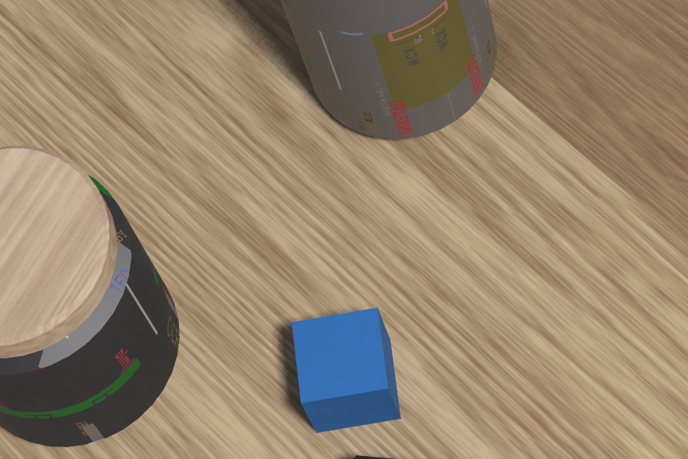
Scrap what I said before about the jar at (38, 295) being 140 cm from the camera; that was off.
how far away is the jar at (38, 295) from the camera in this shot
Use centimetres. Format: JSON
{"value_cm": 85.5}

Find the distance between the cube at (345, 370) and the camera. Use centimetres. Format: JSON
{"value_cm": 90.1}

